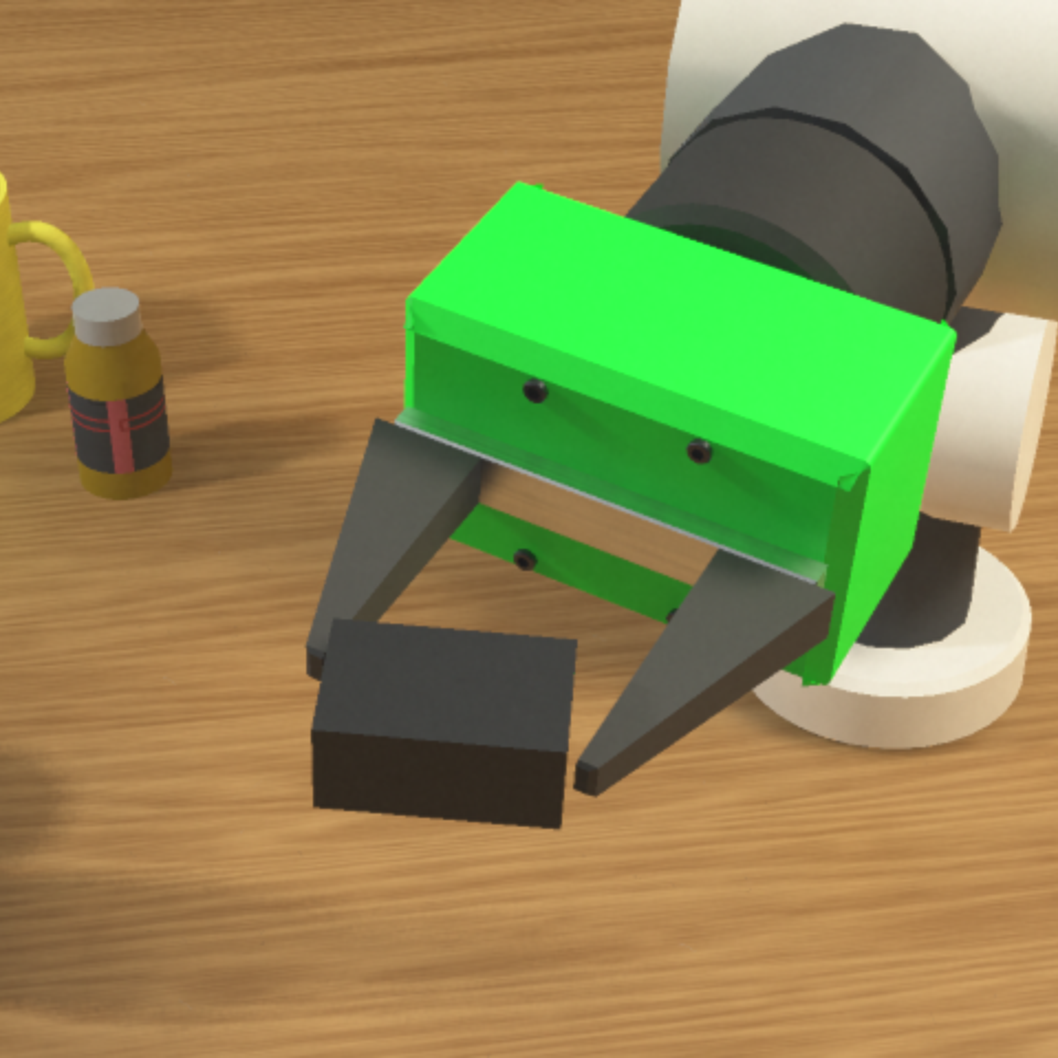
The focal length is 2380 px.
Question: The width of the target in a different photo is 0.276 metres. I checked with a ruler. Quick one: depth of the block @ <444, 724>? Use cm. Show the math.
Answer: Physical size: about 4.3 cm
Opposite edges: (315, 712), (567, 734)
Size in pixels = sqrt((567 - 315)^2 + (734 - 712)^2) = 253 px
Depth = focal length * physical size / size in pixels = 2380 * 4.3 / 253 = 40.5 cm
